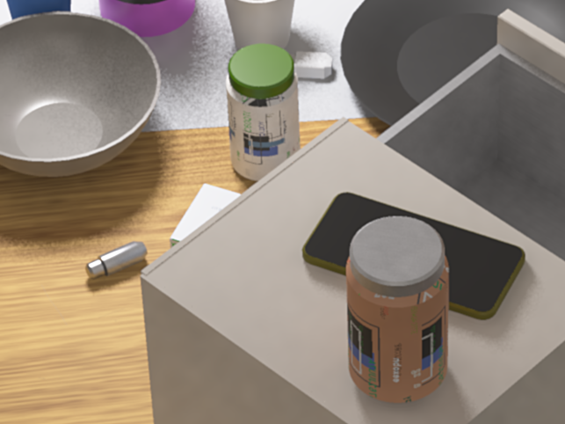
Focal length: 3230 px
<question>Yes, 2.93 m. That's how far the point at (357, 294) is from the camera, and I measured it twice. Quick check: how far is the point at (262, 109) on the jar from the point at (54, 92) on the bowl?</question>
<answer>0.32 m</answer>
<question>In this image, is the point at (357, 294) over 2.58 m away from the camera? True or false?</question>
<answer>True</answer>
